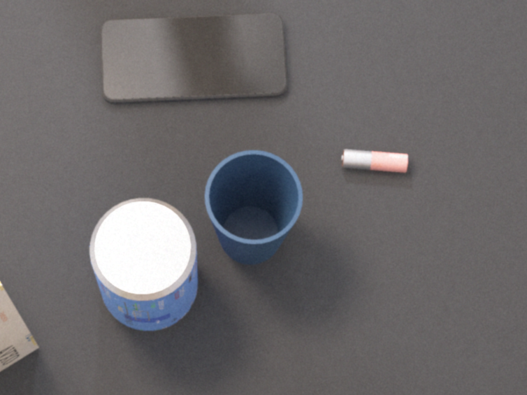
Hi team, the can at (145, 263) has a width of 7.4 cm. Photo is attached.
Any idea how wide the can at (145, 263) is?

7.4 cm

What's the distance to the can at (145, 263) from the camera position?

It's 103.3 cm away.

